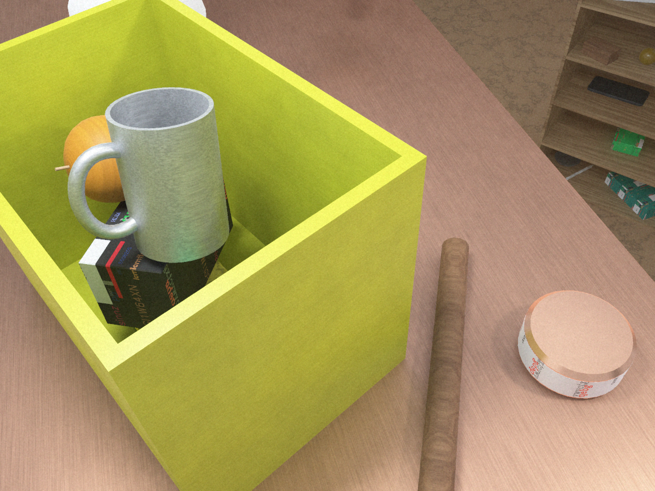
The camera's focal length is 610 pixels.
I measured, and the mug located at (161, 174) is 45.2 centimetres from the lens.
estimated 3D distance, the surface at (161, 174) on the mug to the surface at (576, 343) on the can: 39.1 centimetres
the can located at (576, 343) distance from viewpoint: 55.1 centimetres
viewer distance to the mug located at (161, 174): 45.2 centimetres
